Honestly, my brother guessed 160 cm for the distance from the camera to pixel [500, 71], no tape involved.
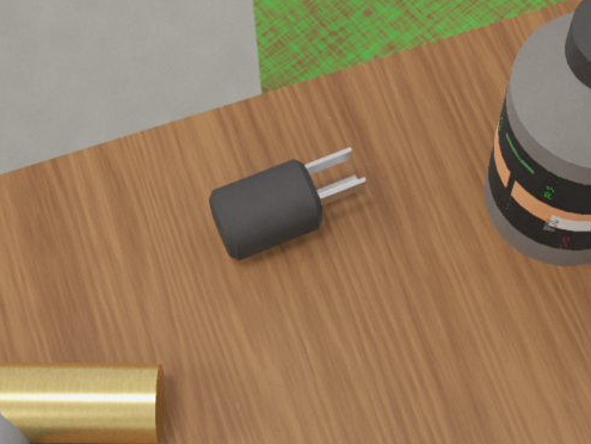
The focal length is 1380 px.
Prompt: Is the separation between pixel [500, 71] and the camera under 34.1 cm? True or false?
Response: false

